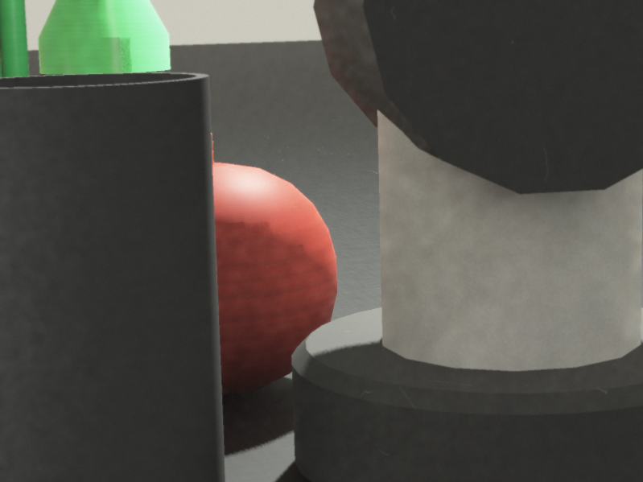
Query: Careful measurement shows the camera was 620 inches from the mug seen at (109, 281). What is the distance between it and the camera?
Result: Roughly 13 inches. The 620 inches figure must have the wrong number or unit.
